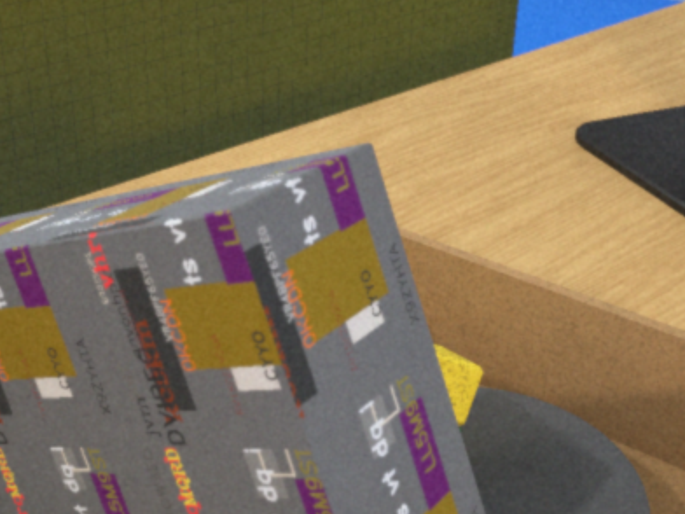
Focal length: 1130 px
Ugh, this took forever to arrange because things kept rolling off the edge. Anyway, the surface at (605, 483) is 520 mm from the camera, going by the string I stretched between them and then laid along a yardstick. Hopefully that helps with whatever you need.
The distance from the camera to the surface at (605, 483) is 520 mm.
